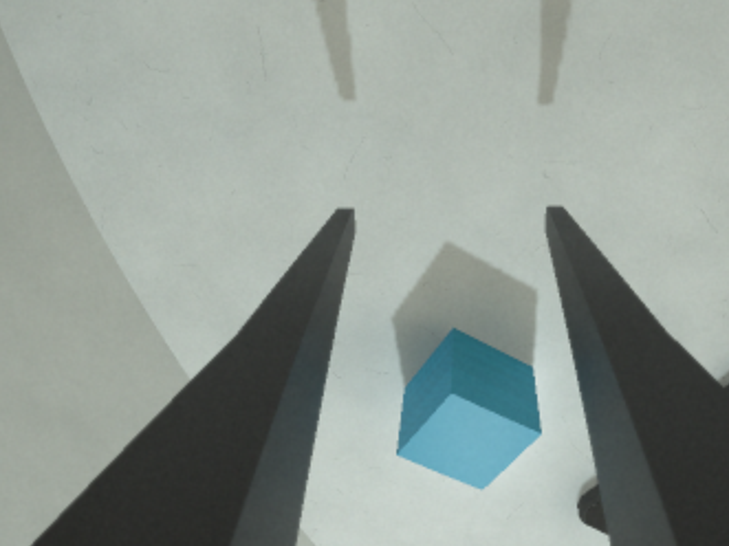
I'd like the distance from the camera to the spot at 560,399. 8.1 inches.
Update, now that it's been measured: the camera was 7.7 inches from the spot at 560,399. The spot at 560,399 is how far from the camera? 7.7 inches.
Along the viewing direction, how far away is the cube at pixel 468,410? 6.5 inches.
